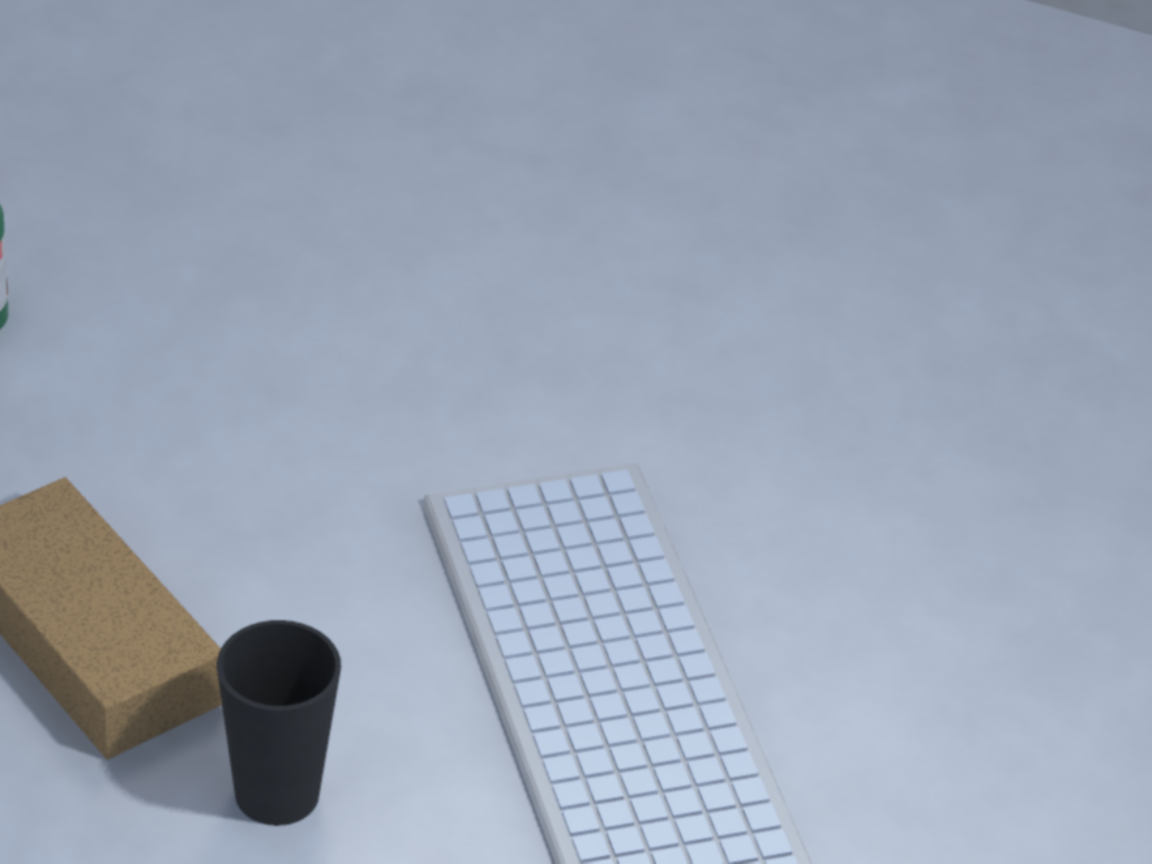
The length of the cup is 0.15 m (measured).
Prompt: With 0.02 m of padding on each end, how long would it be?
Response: 0.19 m

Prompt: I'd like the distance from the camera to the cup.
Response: 2.67 m

